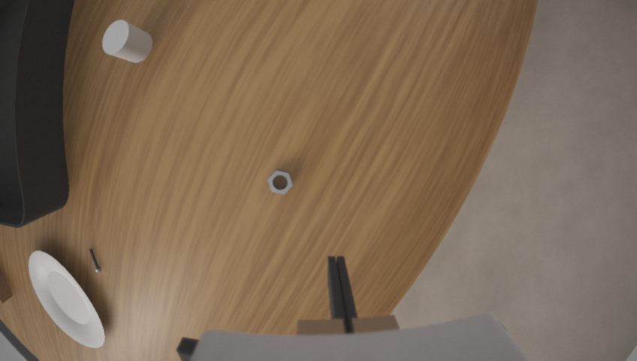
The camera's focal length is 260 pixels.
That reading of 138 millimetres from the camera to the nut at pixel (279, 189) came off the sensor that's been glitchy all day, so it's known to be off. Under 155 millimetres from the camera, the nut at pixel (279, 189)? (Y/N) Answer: N.
